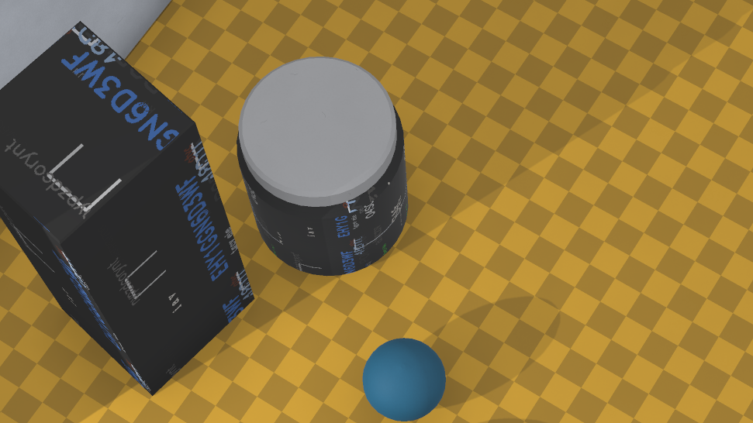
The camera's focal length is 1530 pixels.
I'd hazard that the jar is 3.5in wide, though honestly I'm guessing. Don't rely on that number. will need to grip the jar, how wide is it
Probably around 3.2in.

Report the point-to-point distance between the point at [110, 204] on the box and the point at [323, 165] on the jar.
Roughly 5.6in.

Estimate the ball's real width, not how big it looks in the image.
Looks like 1.6in.

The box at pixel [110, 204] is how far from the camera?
About 24.5in from the camera.

